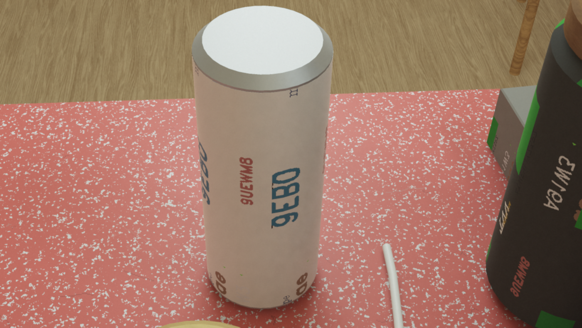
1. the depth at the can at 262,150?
~296 mm
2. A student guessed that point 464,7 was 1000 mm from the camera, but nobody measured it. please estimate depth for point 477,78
~2083 mm
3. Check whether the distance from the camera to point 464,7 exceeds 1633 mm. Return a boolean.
True
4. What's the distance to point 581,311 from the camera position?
~339 mm
